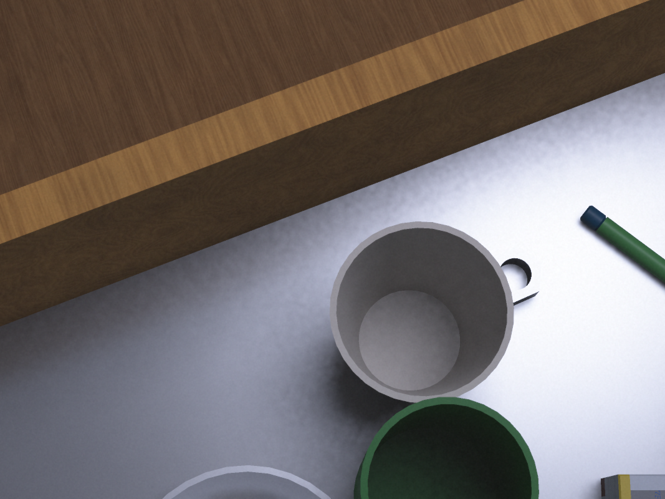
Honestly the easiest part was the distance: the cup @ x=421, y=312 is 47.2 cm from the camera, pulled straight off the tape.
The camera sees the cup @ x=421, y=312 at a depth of 47.2 cm.
